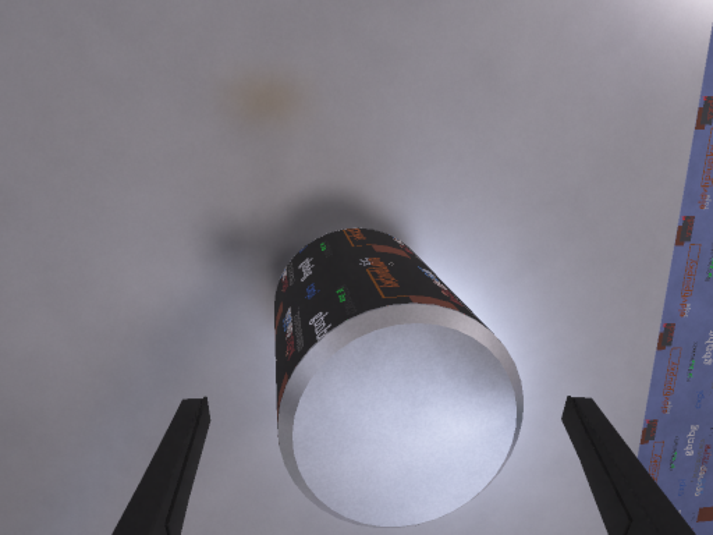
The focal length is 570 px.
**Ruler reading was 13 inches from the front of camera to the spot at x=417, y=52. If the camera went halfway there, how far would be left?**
That would be 6.5 inches.

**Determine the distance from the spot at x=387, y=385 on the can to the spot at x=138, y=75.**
Straight line: 8.7 inches.

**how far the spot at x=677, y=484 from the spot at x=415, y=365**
Straight line: 80.2 inches.

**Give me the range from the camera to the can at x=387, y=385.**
That's 8.5 inches.

